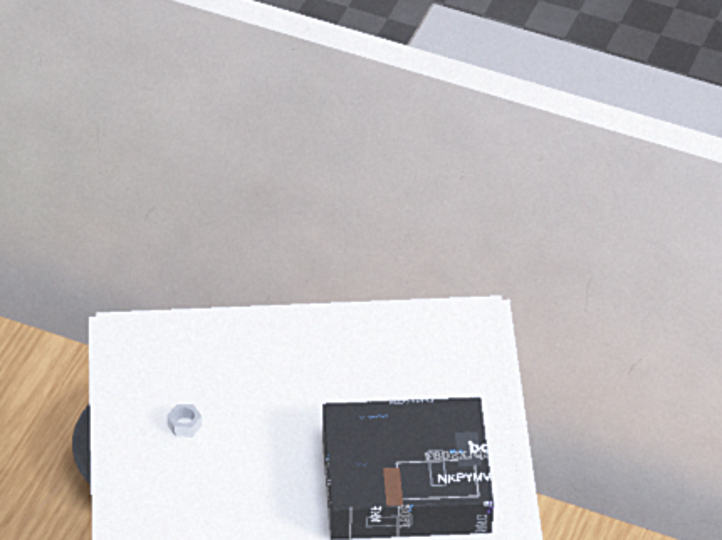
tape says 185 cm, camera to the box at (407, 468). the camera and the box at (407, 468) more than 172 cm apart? Yes
